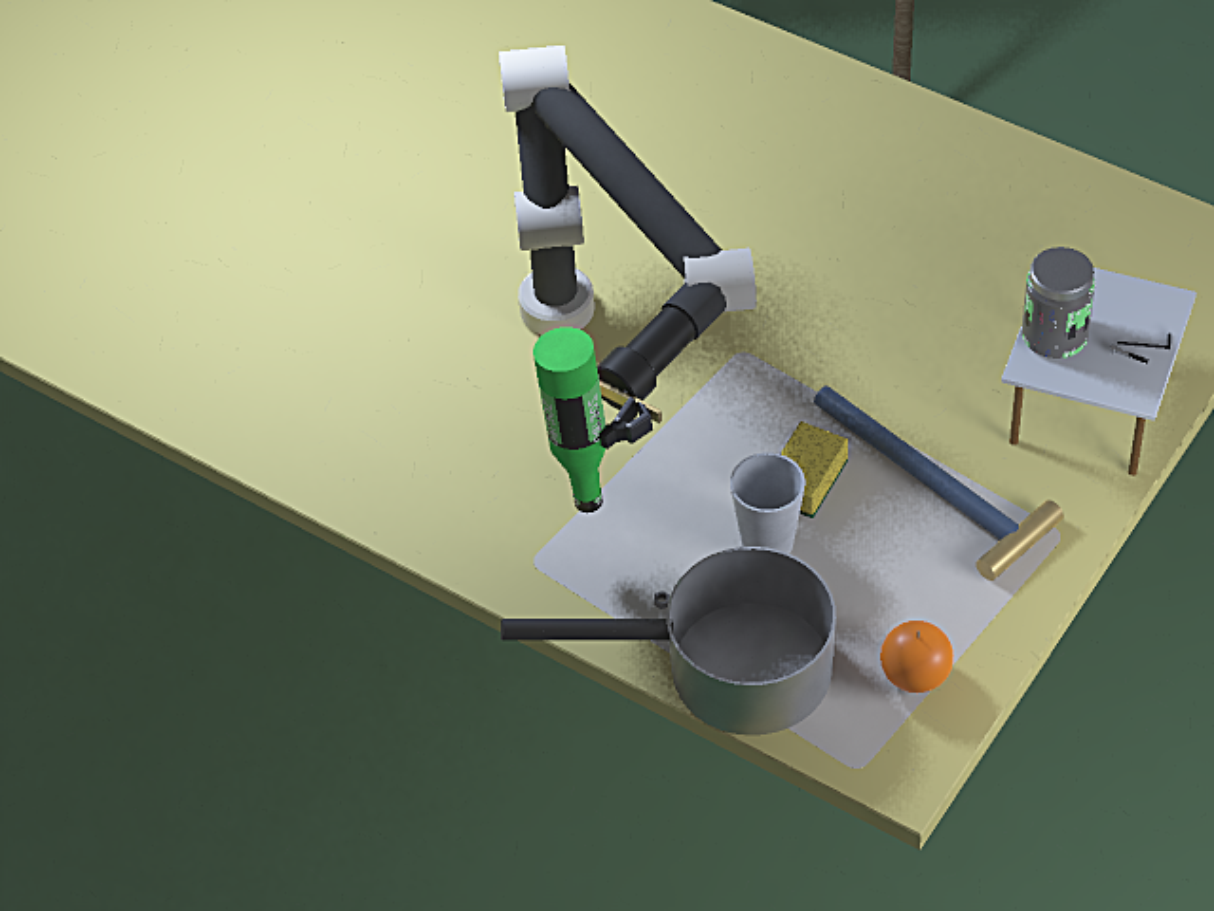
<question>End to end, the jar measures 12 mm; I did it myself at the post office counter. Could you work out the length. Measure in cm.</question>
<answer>Roughly 12 centimetres. The 12 mm figure must have the wrong number or unit.</answer>
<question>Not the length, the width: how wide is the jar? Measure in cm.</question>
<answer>7 centimetres</answer>
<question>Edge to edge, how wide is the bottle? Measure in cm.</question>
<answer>6 centimetres</answer>
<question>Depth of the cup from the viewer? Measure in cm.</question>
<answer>304 centimetres</answer>
